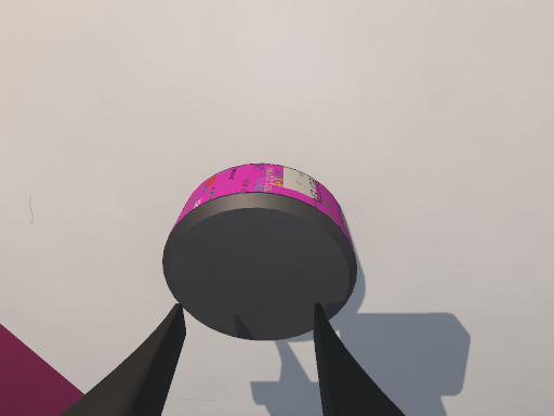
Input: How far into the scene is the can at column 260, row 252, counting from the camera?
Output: It's roughly 130 millimeters from the lens.
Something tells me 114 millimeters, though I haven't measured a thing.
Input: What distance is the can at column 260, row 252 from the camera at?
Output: Depth: 130 millimeters.
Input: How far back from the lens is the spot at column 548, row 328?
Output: Maybe 200 millimeters.
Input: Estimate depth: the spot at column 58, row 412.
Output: 2015 millimeters from the camera.
